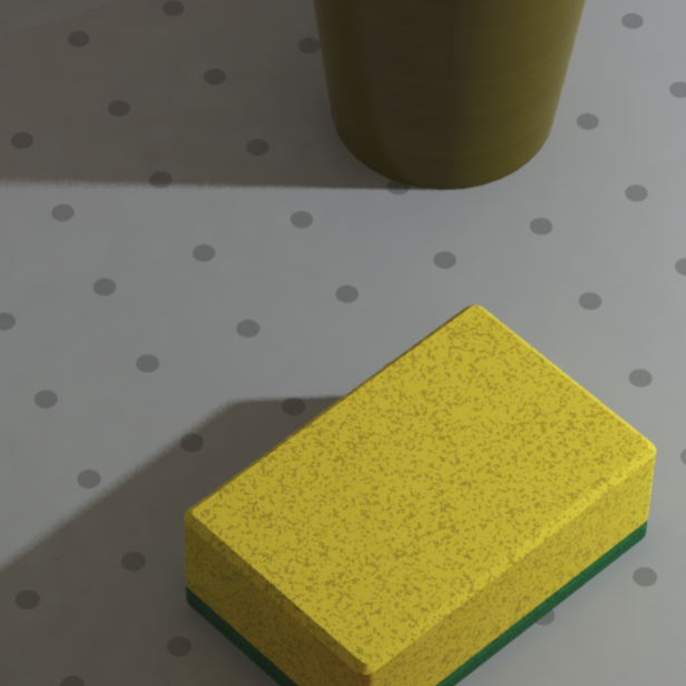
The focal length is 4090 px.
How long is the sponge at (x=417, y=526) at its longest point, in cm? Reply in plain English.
My estimate is 10.7cm.
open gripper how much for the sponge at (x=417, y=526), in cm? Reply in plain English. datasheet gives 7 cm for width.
7cm wide.
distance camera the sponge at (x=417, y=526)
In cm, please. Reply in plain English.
95cm from the camera.
